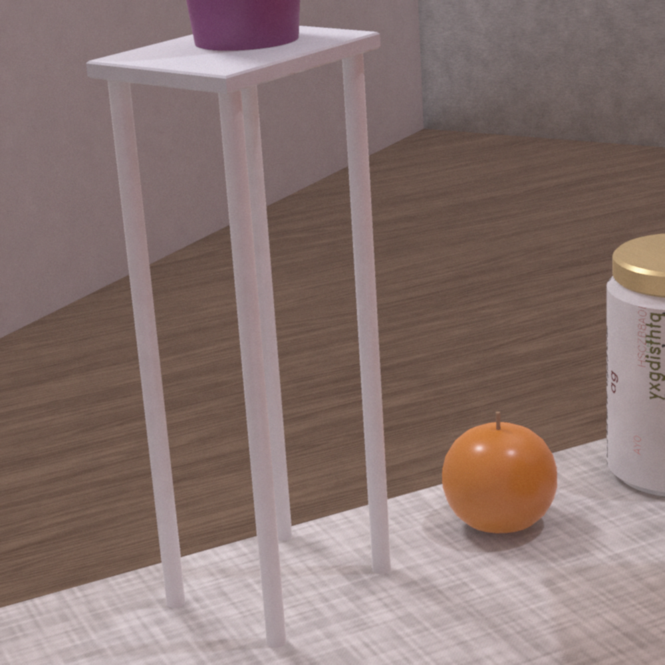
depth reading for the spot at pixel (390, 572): 85.4 centimeters
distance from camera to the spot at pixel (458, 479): 86.6 centimeters
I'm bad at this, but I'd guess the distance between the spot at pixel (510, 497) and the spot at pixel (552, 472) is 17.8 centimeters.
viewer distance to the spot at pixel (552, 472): 87.1 centimeters
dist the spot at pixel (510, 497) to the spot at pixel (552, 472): 3.2 centimeters
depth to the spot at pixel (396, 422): 278.8 centimeters
